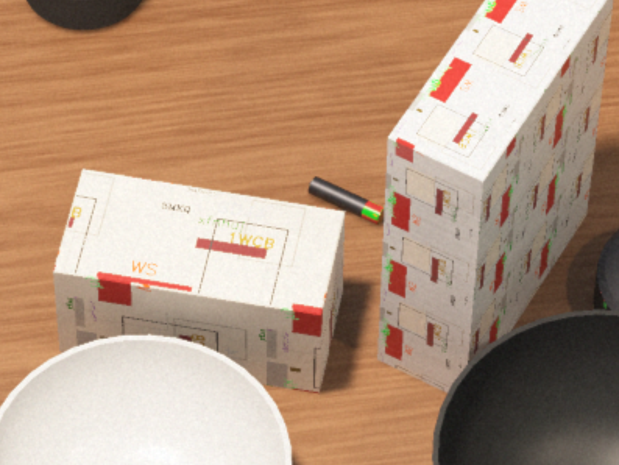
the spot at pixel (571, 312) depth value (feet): 6
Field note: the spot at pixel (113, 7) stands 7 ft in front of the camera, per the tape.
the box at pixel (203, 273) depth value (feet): 6
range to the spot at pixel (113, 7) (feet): 7
